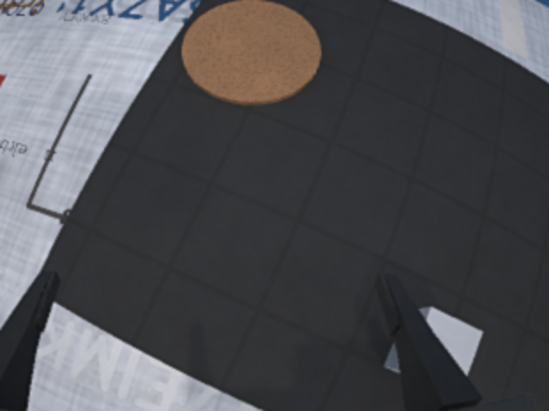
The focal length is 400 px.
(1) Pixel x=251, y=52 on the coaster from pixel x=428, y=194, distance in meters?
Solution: 0.149 m.
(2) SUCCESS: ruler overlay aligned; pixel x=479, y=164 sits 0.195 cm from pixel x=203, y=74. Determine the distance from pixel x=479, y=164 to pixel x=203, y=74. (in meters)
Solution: It looks closer to 0.195 m, so I'd double-check that 0.195 cm.
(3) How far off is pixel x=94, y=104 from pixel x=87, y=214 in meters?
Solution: 0.081 m.
